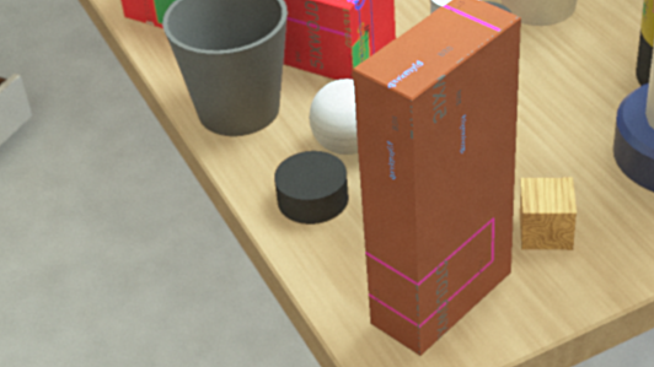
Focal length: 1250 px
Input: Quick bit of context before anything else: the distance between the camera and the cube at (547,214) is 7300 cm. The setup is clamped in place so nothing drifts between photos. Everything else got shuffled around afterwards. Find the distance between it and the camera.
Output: Roughly 74.9 cm. The 7300 cm figure must have the wrong number or unit.
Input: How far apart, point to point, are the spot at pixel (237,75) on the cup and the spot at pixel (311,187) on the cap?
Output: 9.4 cm
